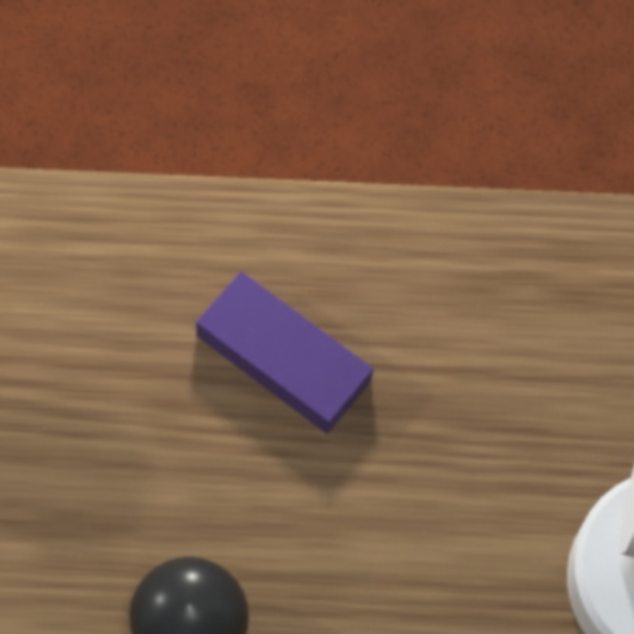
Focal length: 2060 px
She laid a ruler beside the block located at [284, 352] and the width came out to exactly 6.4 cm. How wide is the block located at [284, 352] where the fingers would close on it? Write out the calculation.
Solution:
Real size ≈ 6.4 cm, as given
No estimate is needed, so the answer is 6.4 cm.
